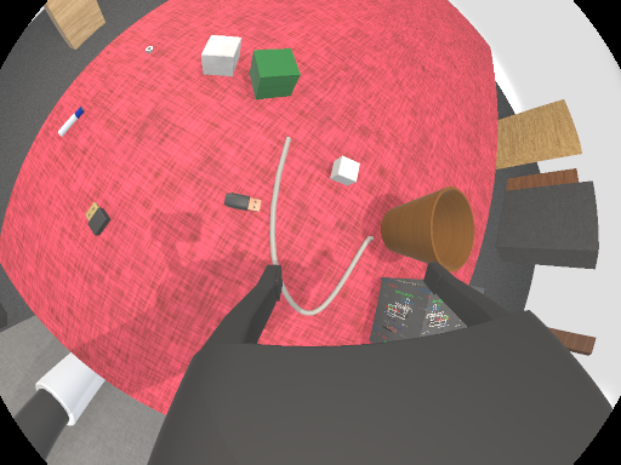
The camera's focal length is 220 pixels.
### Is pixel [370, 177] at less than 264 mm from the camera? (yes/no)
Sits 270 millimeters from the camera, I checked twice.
no

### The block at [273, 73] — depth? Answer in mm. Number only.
183

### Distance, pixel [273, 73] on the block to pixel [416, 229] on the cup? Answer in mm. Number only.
219

